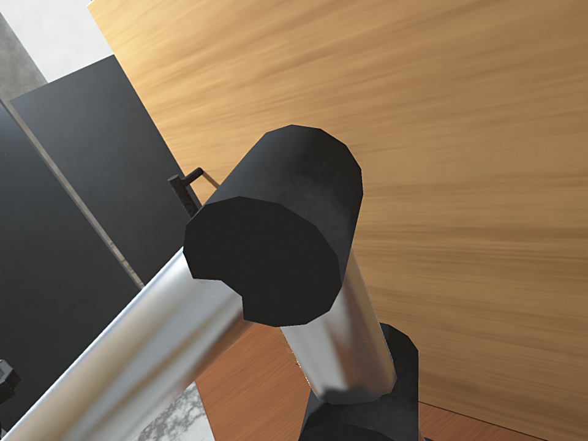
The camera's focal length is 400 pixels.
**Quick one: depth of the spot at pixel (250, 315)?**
Around 19 cm.

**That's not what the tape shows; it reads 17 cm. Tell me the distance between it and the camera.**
17 cm.

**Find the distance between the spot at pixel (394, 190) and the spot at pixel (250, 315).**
Around 12 cm.

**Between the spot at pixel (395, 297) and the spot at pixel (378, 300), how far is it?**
Around 2 cm.

